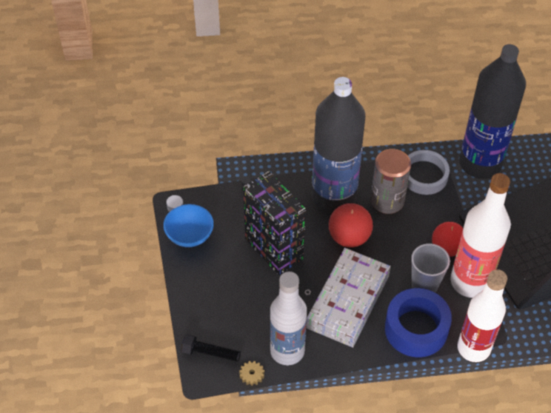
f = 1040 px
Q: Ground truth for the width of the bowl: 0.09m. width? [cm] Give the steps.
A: Physical size ≈ 9.0 cm (as stated)
So the width is 9.0 cm.
